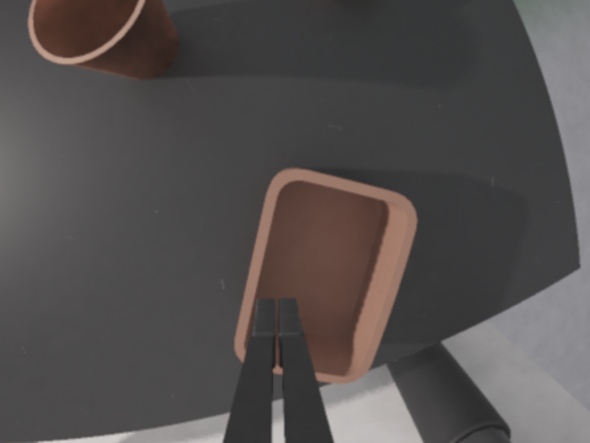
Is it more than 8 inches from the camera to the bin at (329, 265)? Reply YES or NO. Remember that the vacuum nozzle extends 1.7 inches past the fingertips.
YES
